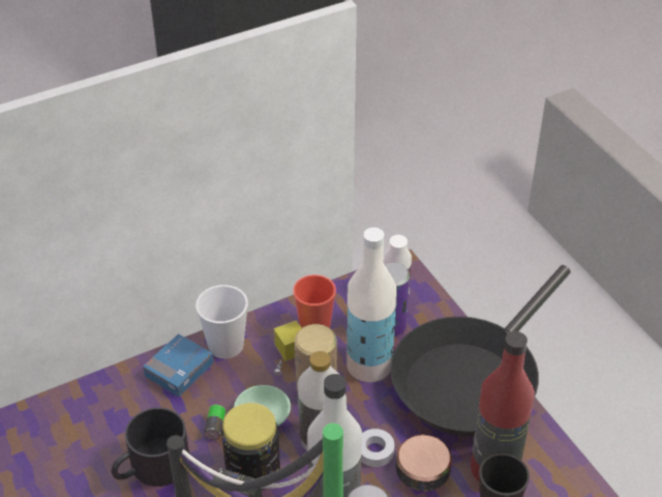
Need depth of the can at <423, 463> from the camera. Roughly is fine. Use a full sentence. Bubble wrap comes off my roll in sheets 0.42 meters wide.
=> The distance between the lens and the can at <423, 463> is 1.8 meters.
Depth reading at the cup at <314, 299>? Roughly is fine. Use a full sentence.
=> The camera depth at the cup at <314, 299> is 2 meters.
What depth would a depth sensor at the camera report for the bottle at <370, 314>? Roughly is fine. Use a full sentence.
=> Measured from the camera, the bottle at <370, 314> is 1.8 meters away.
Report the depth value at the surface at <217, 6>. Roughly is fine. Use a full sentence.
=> Relative to the camera, the surface at <217, 6> sits at a depth of 3.2 meters.
